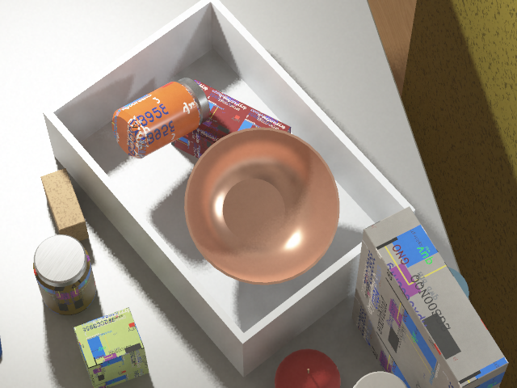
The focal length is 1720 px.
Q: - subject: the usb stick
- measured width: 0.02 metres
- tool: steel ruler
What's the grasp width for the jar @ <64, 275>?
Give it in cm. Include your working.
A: Distance: about 200.3 cm
Endpoints: (38, 283), (90, 266)
Apparent size = sqrt((90 - 38)^2 + (283 - 266)^2) = 55 px
Real size = distance * apparent size / focal length = 200.3 * 55 / 1720 = 6.4 cm
